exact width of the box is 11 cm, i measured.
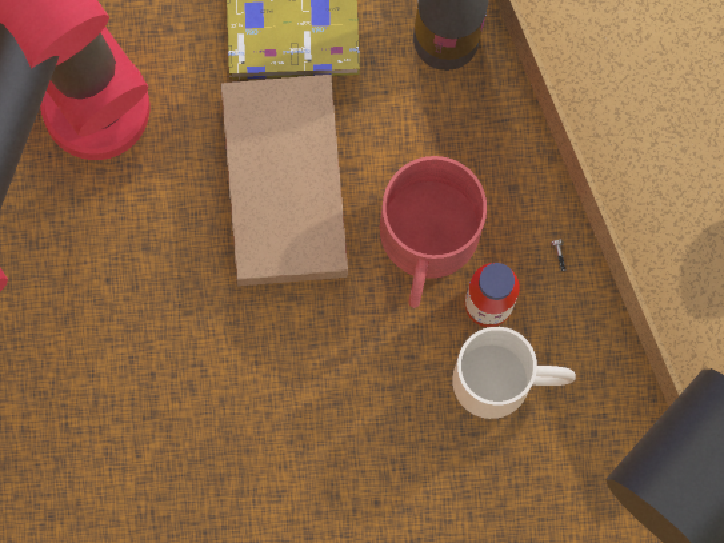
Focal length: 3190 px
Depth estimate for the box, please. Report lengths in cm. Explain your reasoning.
Actual size = 11.0 cm (given)
Endpoints: (230, 184), (339, 175)
Size in pixels = sqrt((339 - 230)^2 + (184 - 175)^2) = 109 px
Distance from the camera = focal length * actual size / size in pixels = 3190 * 11.0 / 109 = 321.9 cm
